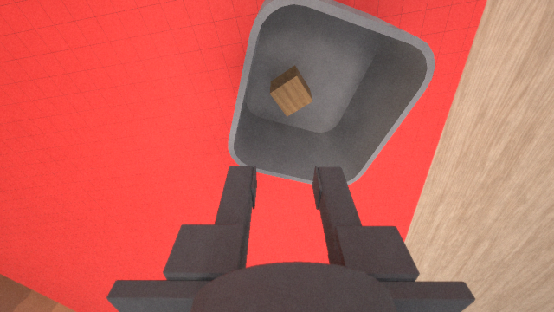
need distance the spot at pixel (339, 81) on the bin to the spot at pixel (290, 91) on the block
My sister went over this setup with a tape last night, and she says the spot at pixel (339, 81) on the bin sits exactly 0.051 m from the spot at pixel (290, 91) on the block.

Using the given value, 0.051 m.

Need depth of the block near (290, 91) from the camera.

It's 0.181 m away.

